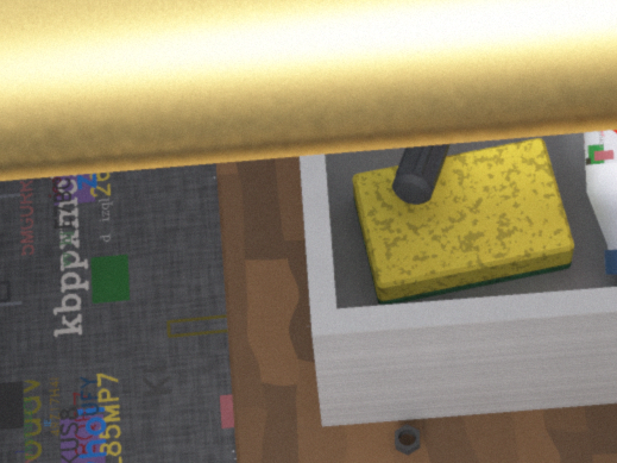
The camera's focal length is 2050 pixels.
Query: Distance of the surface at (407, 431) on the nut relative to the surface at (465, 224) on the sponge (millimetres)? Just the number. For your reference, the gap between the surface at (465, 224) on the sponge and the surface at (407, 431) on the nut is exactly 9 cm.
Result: 90
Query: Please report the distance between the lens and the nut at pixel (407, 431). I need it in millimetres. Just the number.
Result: 838
